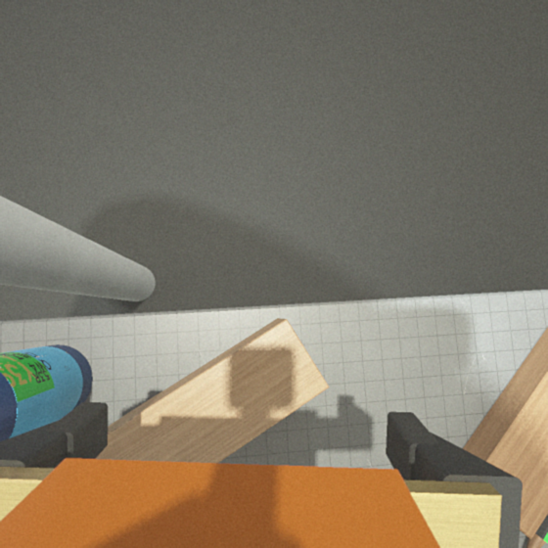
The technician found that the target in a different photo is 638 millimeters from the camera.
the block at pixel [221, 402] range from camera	186 millimeters
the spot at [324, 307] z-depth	249 millimeters
